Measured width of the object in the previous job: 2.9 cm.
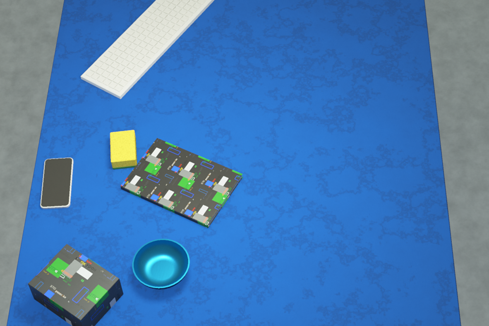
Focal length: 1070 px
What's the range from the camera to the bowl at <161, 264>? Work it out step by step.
Physical span ≈ 12.6 cm
Endpoints: (132, 264), (189, 264)
Span in the image = 189 − 132 = 57 px
Distance = focal length × physical span / span in the image = 1070 × 12.6 / 57 = 236.5 cm
